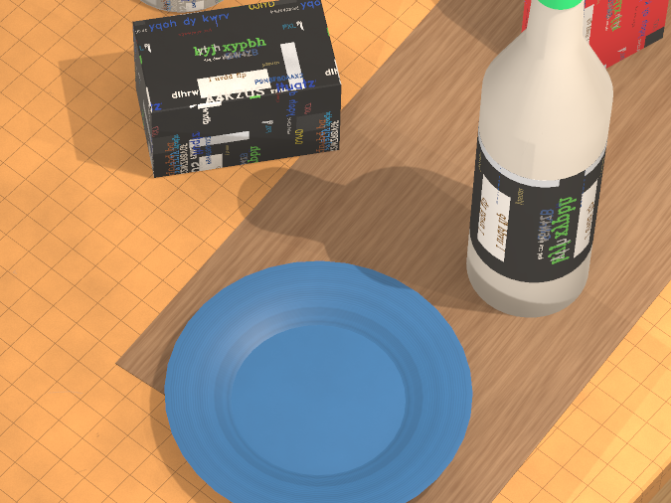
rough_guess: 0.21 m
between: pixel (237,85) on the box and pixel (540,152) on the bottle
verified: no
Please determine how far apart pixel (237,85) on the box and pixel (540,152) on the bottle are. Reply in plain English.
Measured point to point, pixel (237,85) on the box and pixel (540,152) on the bottle are 0.24 m apart.
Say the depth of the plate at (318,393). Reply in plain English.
Measured from the camera, the plate at (318,393) is 2.17 m away.
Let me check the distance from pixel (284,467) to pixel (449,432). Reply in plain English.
The straight-line distance between pixel (284,467) and pixel (449,432) is 0.1 m.
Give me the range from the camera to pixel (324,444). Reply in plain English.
Pixel (324,444) has a depth from the camera of 2.15 m.
